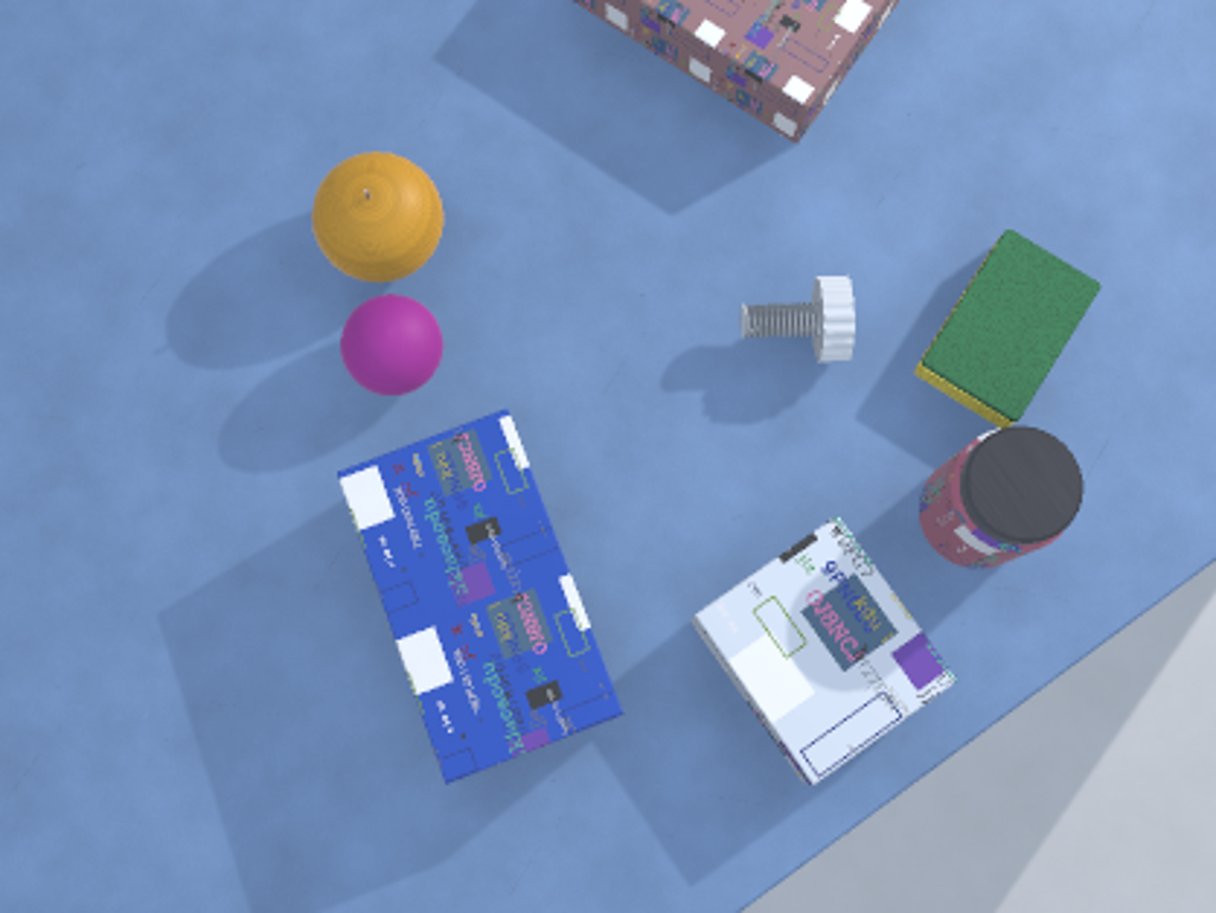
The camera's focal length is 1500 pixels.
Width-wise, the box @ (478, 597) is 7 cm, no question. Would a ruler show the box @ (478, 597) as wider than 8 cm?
No.
